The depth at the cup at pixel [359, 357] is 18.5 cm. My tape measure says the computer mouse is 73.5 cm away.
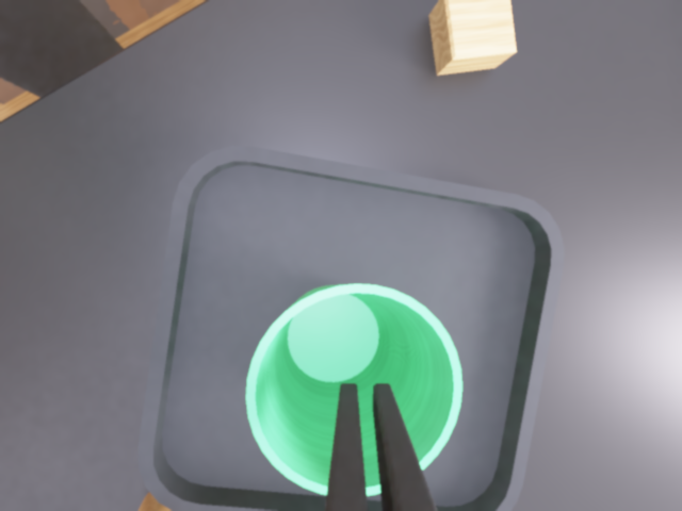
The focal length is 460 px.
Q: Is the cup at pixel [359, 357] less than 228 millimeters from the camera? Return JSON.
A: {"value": true}
